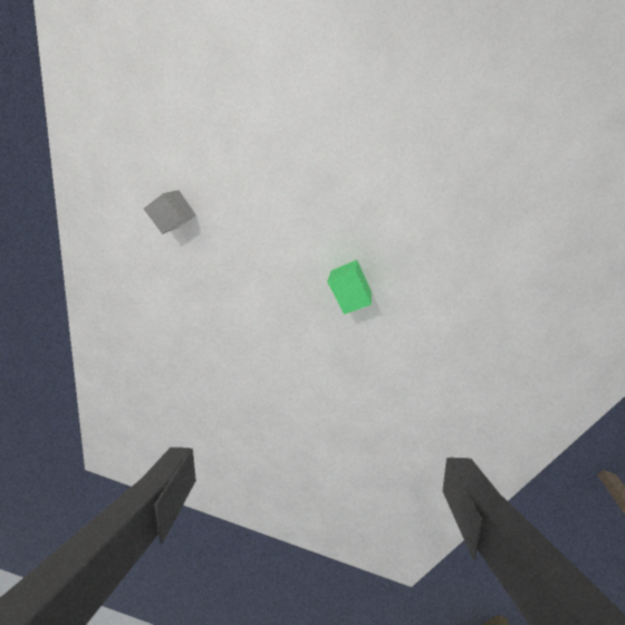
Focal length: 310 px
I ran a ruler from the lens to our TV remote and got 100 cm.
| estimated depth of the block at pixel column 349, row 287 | 38 cm |
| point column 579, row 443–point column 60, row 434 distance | 269 cm |
